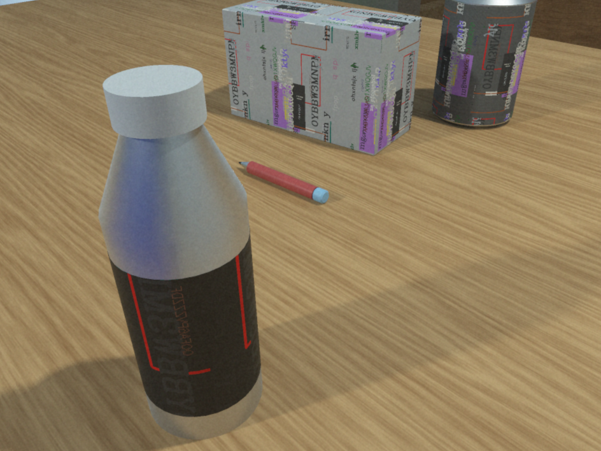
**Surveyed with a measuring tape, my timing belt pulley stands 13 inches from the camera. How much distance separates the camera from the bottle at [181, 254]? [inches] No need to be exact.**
7 inches

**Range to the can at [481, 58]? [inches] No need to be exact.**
18 inches

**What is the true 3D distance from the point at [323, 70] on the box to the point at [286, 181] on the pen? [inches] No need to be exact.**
4 inches

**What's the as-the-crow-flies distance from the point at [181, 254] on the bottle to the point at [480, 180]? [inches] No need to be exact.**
12 inches

